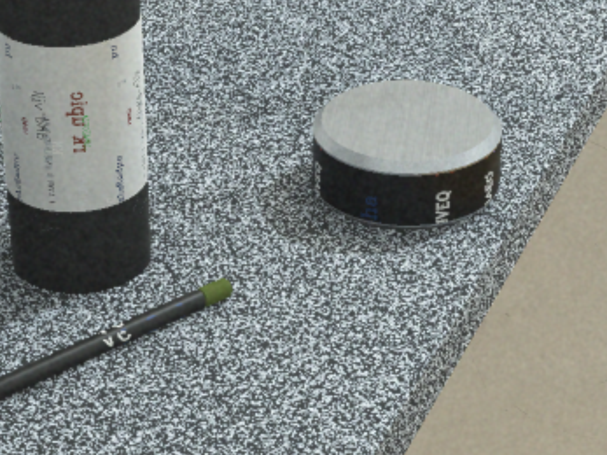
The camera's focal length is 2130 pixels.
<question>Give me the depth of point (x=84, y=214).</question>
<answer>875 millimetres.</answer>
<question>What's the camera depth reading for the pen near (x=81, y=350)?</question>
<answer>845 millimetres.</answer>
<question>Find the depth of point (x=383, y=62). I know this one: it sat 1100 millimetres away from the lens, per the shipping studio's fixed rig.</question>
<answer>1100 millimetres.</answer>
